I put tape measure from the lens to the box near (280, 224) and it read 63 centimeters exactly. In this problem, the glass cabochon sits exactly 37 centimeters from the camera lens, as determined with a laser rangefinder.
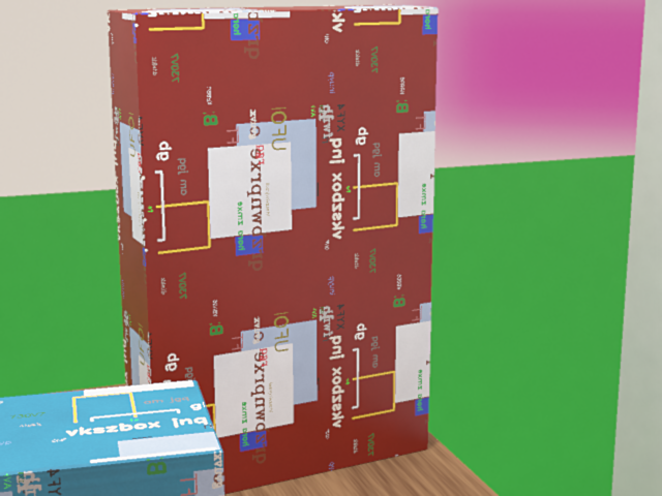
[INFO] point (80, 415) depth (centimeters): 38
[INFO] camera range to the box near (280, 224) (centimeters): 63
